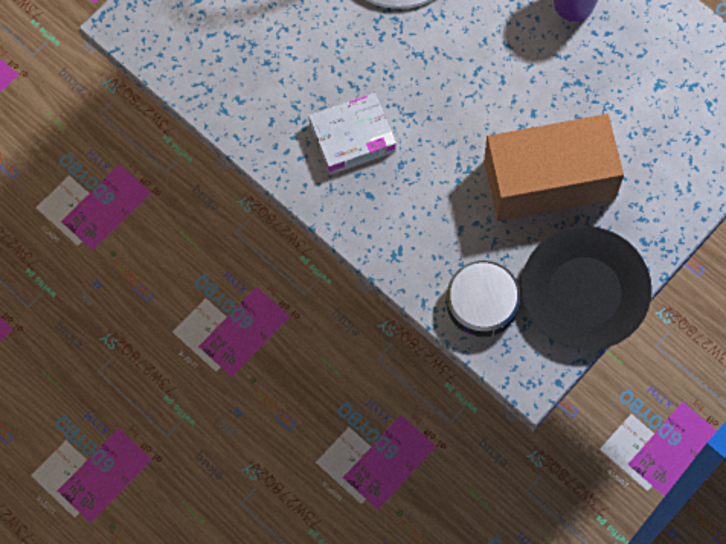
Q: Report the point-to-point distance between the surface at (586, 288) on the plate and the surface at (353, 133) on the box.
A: 1.1ft
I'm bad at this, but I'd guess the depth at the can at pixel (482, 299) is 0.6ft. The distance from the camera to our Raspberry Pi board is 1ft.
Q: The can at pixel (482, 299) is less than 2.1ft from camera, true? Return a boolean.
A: false
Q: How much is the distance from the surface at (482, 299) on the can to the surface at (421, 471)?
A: 2.5ft
